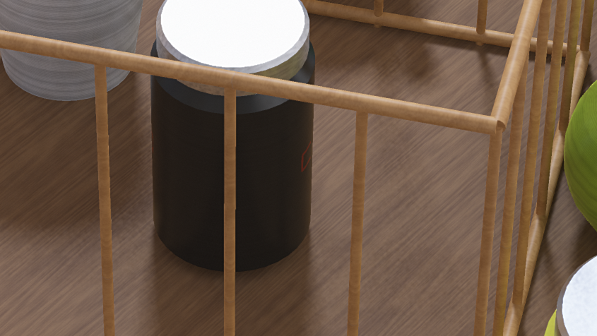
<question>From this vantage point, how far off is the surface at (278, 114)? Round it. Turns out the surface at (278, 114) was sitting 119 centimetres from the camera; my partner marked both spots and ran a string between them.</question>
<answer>Based on your figure, 119 centimetres.</answer>
